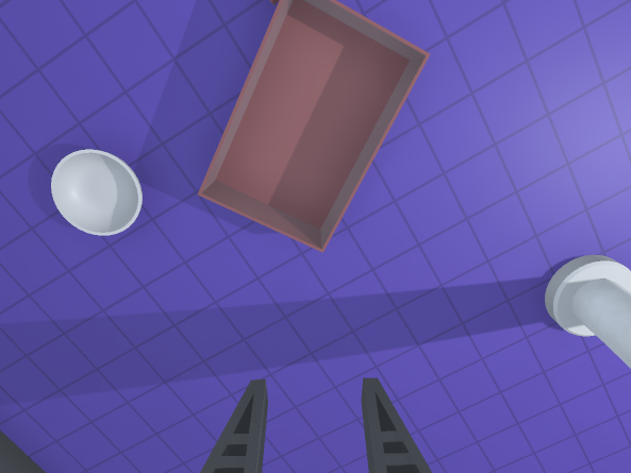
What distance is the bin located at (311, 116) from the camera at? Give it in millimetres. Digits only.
401

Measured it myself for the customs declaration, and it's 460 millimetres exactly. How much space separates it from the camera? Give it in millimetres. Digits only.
460

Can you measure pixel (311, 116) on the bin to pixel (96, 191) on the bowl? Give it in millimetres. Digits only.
257

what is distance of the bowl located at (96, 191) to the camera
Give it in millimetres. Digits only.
484

